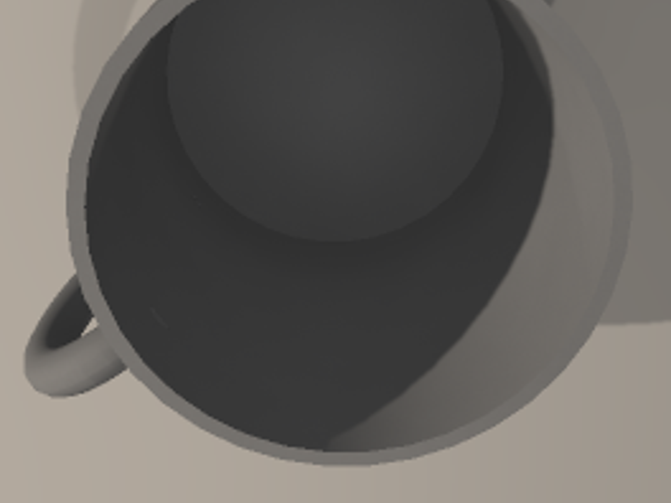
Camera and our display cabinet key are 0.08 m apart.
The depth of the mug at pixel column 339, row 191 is 0.28 m.
